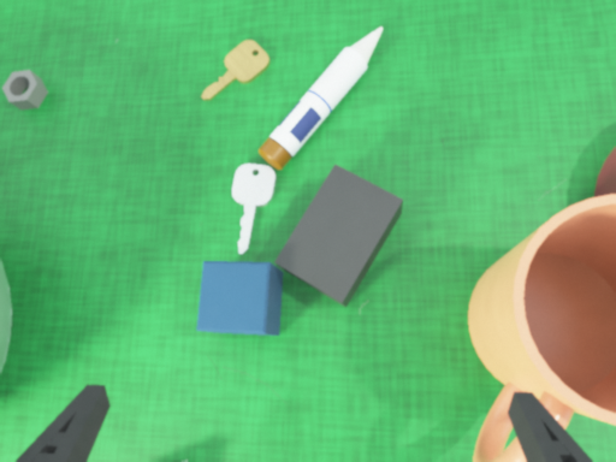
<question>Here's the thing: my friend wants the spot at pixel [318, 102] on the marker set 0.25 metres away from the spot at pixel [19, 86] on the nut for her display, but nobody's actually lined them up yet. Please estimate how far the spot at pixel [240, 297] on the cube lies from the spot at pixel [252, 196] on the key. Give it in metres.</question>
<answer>0.061</answer>
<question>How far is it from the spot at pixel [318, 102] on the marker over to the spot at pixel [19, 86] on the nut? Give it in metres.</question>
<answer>0.183</answer>
